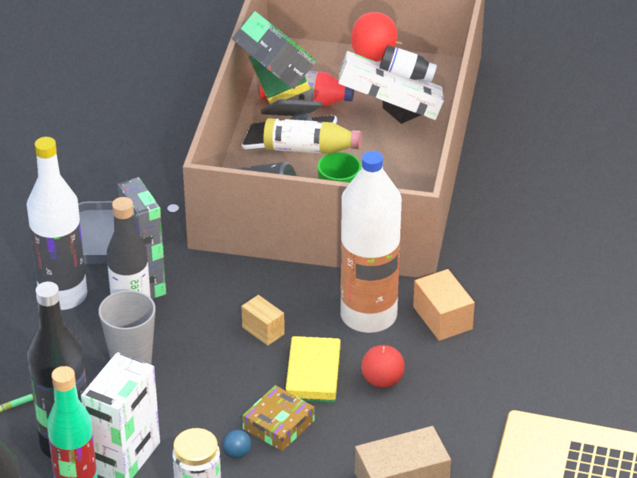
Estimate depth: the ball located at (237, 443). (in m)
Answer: 2.81 metres
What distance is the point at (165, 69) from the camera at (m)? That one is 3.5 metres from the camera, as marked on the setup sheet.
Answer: 3.5 metres
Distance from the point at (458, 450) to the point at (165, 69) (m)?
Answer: 1.02 metres
